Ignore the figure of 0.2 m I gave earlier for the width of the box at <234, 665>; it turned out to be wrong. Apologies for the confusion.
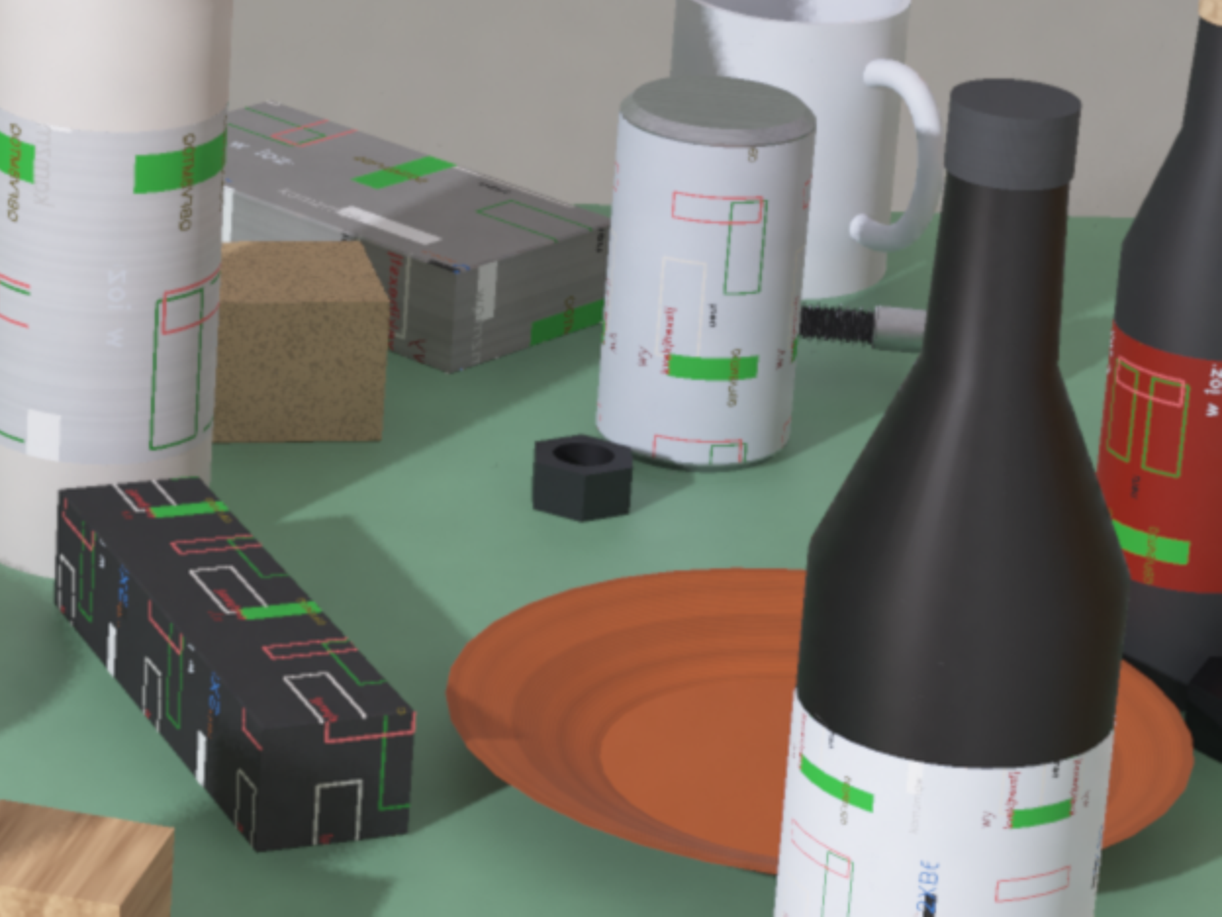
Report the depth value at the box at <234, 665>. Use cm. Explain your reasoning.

True size ≈ 6.0 cm
Endpoints: (153, 726), (310, 599)
Size in pixels = sqrt((310 - 153)^2 + (726 - 599)^2) = 202 px
Focal length ≈ 5400 px
Distance from the camera = focal length * true size / size in pixels = 5400 * 6.0 / 202 = 160.4 cm
